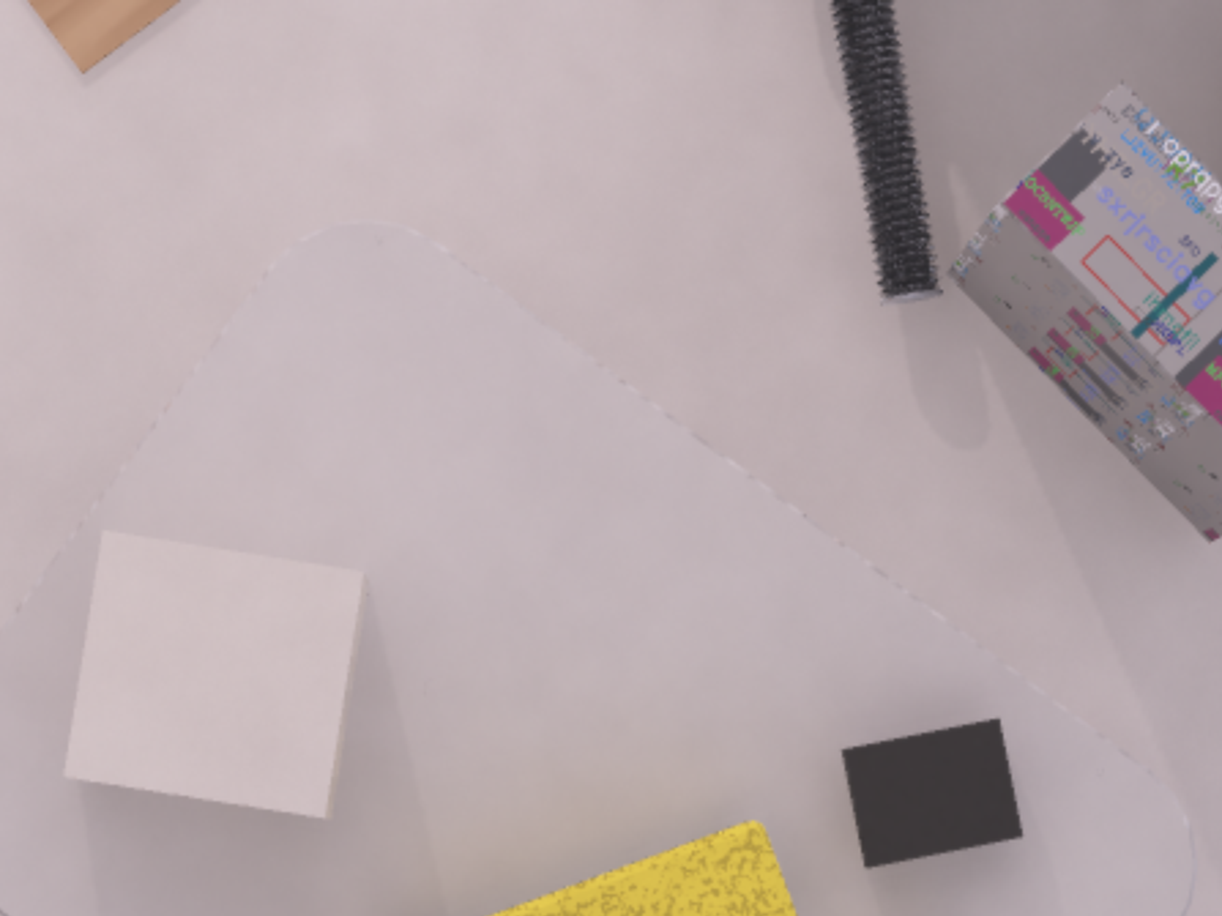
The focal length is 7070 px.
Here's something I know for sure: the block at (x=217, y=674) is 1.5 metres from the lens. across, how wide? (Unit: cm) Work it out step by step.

Depth: about 150.0 cm, as given
Edges: (83, 653), (347, 695)
Apparent size = sqrt((347 - 83)^2 + (695 - 653)^2) = 267 px
Actual size = depth * apparent size / focal length = 150.0 * 267 / 7070 = 5.7 cm
